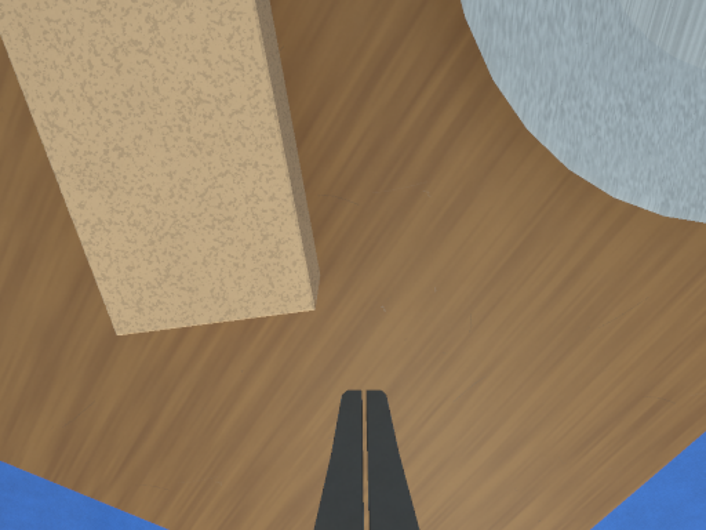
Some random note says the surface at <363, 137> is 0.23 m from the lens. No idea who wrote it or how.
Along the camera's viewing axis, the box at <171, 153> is 0.15 m out.
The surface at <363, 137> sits 0.18 m from the camera.
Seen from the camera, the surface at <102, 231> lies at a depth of 0.16 m.
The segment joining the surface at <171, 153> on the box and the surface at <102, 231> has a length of 0.04 m.
